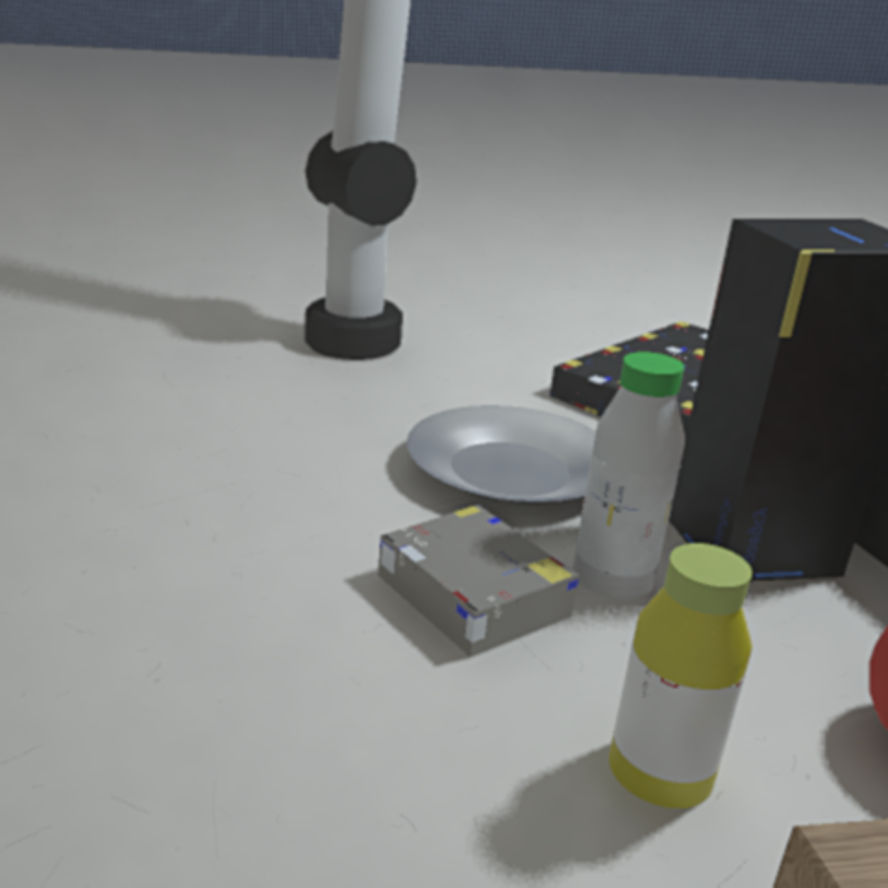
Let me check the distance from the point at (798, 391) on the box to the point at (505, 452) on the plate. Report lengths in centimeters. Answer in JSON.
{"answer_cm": 22.3}

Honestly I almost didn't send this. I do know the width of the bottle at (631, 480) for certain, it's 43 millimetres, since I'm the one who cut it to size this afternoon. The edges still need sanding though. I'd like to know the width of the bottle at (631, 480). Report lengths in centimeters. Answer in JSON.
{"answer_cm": 4.3}

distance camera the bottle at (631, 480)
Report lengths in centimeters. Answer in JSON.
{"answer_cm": 50.1}

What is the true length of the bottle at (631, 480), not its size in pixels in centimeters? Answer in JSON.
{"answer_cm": 13.4}

